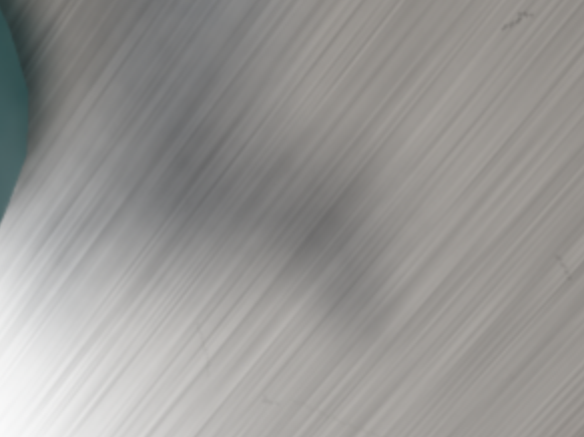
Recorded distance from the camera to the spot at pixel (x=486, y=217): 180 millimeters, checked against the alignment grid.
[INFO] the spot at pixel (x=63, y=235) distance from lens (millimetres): 170
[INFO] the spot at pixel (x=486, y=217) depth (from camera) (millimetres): 180
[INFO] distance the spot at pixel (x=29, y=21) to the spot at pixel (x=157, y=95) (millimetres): 24
